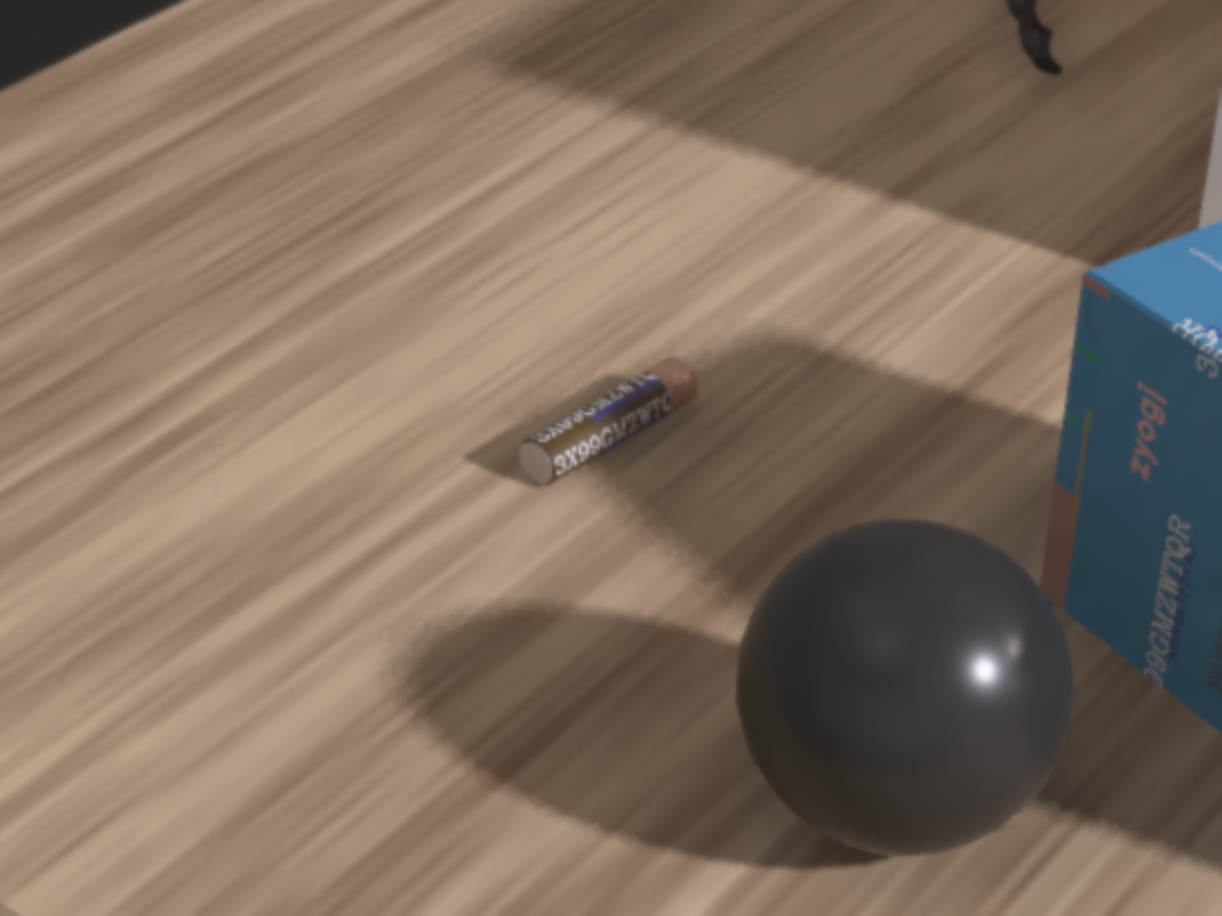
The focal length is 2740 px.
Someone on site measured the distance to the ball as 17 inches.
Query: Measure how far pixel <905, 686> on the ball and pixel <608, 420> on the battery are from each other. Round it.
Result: 5 inches
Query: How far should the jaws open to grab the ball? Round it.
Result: 2 inches
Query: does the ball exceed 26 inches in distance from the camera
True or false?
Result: false
